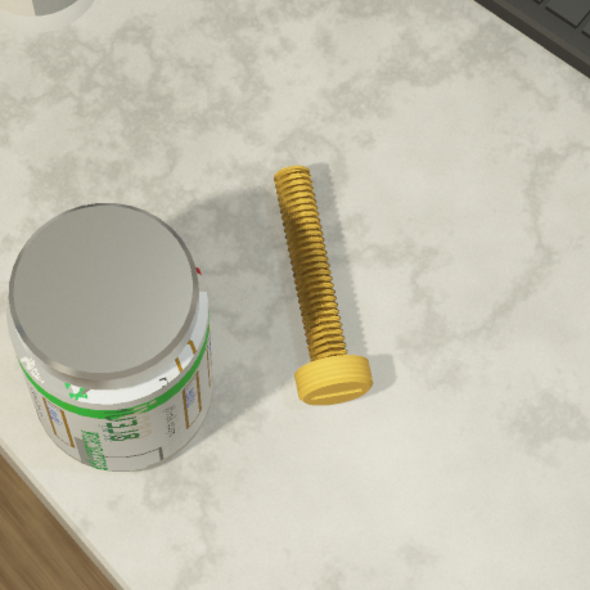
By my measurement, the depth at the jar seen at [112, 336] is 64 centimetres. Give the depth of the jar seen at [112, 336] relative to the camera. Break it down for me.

Distance from the camera = 64.0 cm (your figure)
Answer: 64.0 cm
